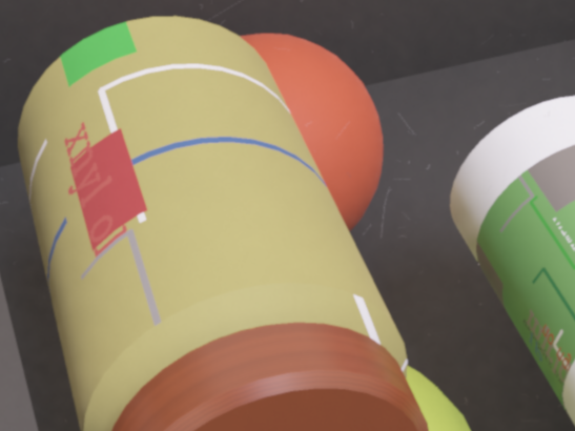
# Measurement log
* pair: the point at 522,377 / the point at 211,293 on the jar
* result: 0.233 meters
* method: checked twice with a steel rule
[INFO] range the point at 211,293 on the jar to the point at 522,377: 0.233 meters
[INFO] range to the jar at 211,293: 0.301 meters
